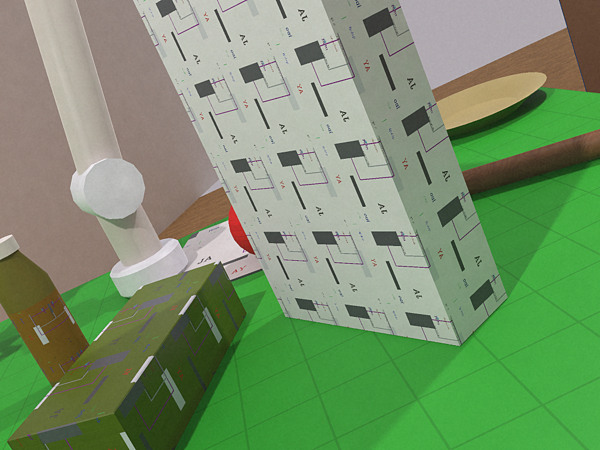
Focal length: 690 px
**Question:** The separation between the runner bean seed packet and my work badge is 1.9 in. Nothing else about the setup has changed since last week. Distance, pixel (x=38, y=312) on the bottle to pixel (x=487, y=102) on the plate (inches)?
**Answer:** About 26.1 in.

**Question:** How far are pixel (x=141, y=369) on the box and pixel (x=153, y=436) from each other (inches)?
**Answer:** Around 1.8 in.

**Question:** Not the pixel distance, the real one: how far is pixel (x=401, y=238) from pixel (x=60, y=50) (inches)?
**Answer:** Roughly 20.1 in.

